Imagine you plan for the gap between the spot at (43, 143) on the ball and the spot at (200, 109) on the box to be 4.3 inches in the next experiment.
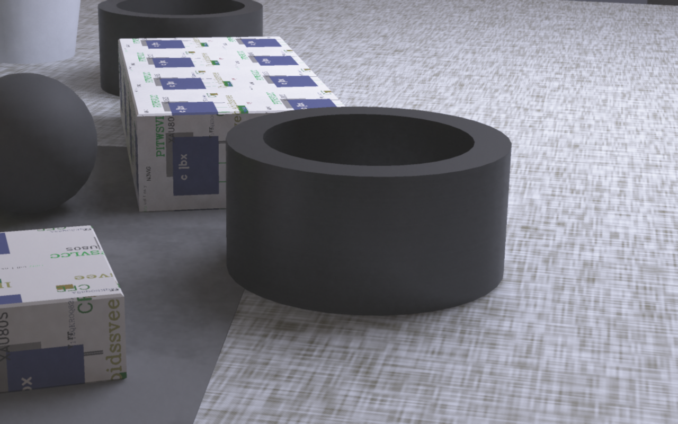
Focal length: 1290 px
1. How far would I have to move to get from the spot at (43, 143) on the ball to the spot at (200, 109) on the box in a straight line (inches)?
2.6 inches
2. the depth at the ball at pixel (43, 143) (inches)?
19.6 inches
